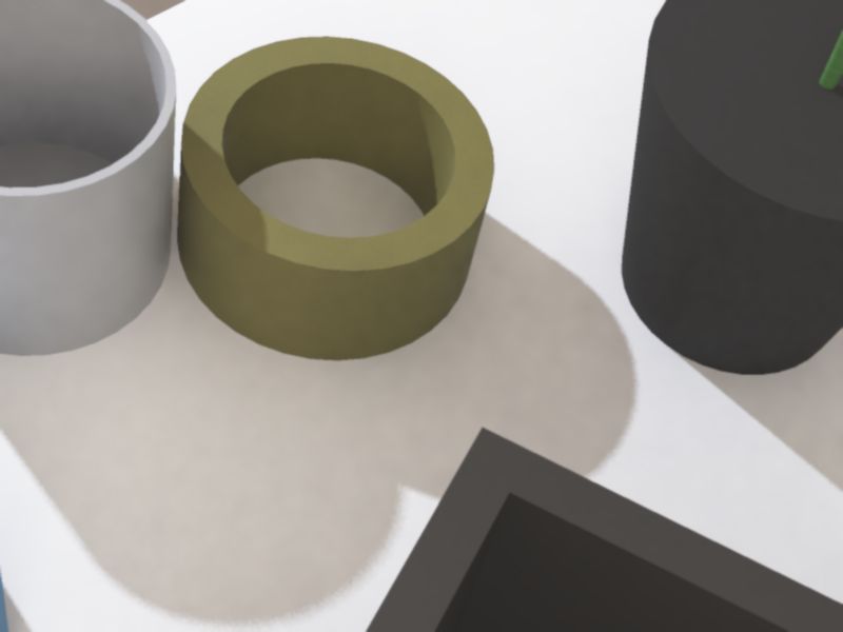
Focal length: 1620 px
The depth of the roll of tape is 0.571 m.
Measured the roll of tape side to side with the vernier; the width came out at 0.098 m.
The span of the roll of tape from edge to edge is 0.098 m.
